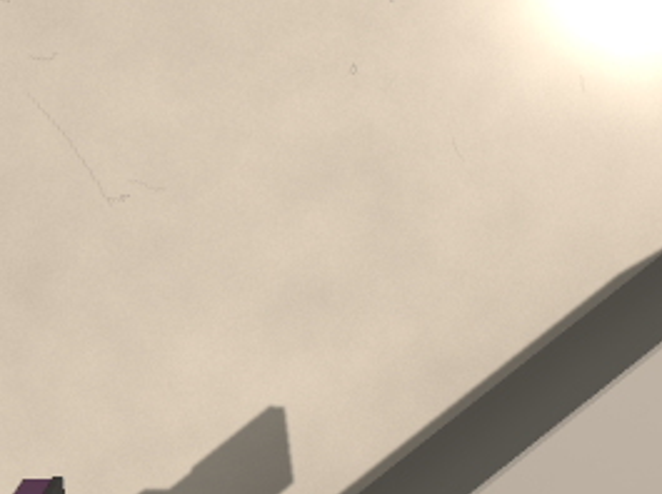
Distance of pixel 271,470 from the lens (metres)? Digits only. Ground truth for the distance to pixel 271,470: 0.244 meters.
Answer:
0.244
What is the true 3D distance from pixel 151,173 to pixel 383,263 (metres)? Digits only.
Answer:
0.063
